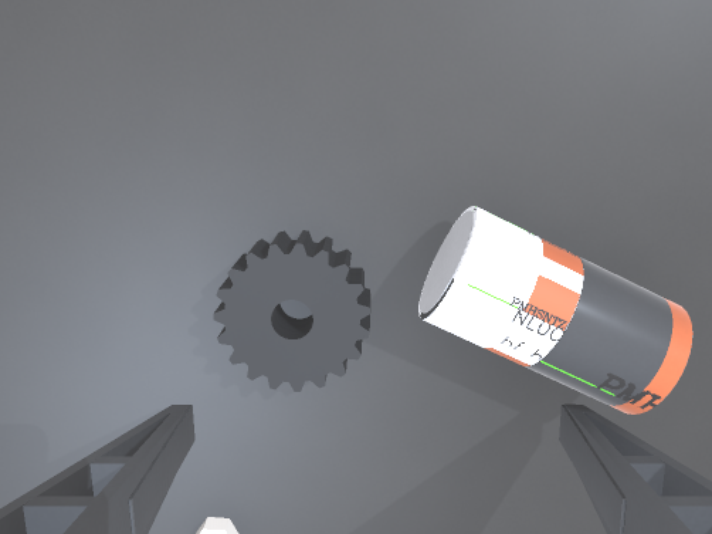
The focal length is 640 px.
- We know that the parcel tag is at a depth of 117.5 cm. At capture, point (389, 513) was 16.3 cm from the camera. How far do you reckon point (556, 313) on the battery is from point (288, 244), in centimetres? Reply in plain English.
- I get 5.8 cm.
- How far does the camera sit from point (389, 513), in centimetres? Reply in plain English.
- 16.3 cm from the camera.
